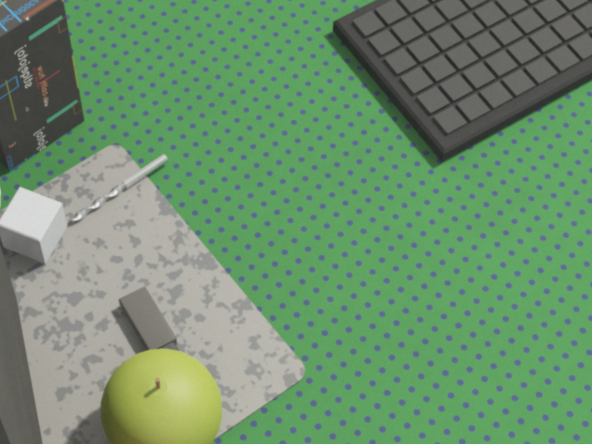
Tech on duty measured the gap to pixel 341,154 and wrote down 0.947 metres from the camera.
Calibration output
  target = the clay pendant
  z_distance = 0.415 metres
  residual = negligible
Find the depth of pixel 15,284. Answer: 0.887 metres.
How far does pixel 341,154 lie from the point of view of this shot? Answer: 0.947 metres.
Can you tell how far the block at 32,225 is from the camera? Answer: 0.875 metres.
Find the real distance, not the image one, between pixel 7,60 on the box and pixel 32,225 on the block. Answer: 0.103 metres.
